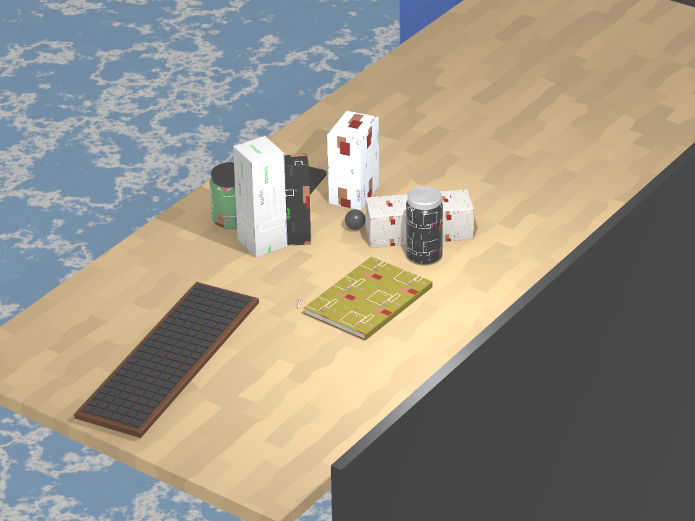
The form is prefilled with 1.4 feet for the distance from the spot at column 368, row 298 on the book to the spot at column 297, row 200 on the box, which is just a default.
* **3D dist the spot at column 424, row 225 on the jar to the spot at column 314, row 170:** 1.3 feet.
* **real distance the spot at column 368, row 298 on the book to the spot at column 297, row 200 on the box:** 0.8 feet.
